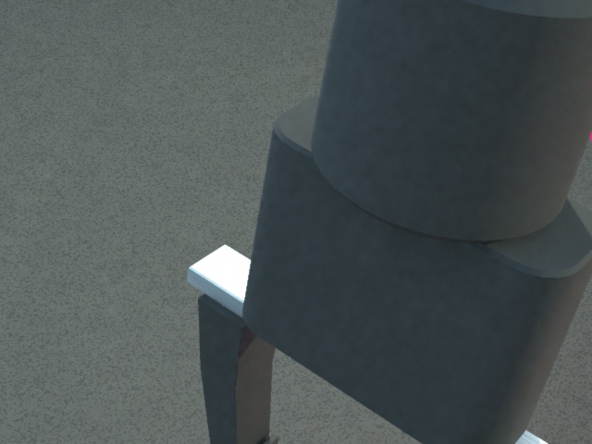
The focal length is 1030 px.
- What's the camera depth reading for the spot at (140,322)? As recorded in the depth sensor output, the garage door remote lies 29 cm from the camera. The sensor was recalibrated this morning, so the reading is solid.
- 188 cm
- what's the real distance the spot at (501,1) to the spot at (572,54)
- 1.7 cm
